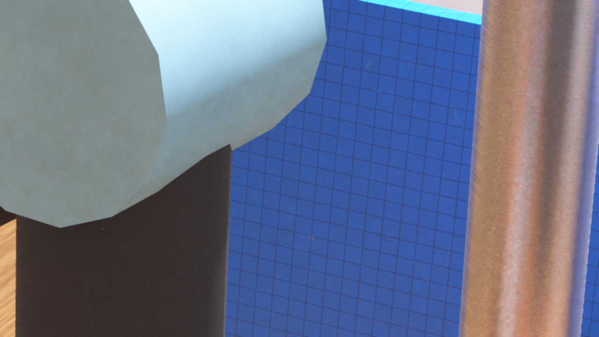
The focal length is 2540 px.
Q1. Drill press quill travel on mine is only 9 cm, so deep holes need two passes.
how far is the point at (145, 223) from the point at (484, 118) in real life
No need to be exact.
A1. The distance from the point at (484, 118) to the point at (145, 223) is 67 cm.

